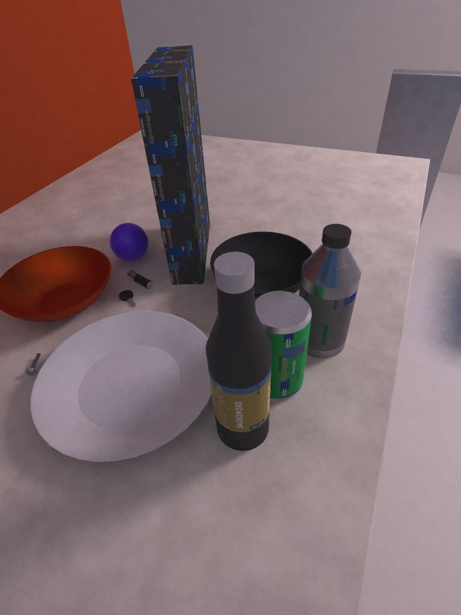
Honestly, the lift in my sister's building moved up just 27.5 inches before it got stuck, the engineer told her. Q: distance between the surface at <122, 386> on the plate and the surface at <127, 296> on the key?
6.9 inches

